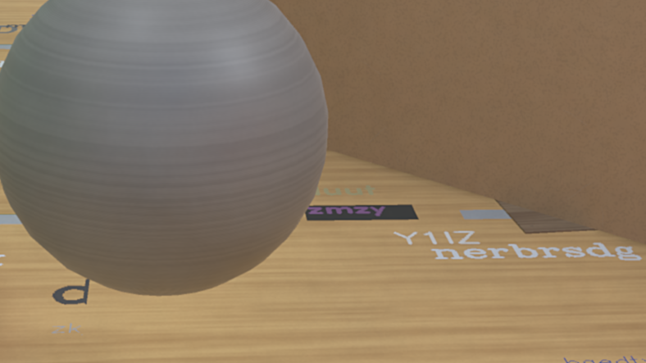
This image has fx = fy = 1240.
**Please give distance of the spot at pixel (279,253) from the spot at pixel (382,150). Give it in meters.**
Around 0.086 m, point to point.

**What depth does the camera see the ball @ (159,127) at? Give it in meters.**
Roughly 0.216 m.

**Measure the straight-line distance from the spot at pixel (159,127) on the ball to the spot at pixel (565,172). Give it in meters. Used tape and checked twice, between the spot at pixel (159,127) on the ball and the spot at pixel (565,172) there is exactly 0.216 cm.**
It looks closer to 0.216 m, so I'd double-check that 0.216 cm.

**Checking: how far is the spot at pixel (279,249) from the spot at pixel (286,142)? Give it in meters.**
Roughly 0.155 m in a straight line.

